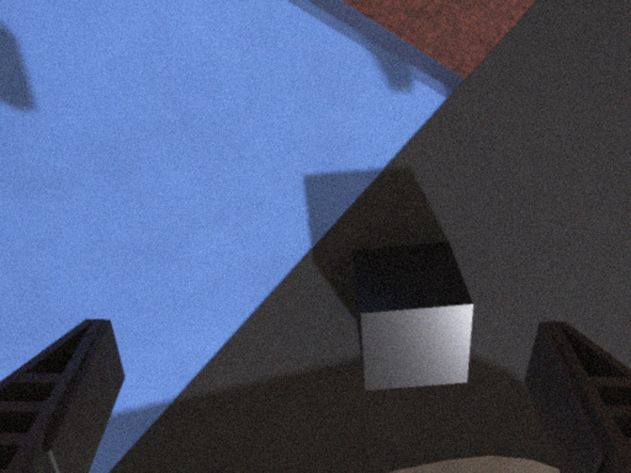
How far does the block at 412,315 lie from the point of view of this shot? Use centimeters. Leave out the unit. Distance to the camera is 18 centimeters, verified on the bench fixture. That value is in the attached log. 18
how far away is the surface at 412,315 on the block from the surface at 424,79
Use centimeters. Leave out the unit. 7.2
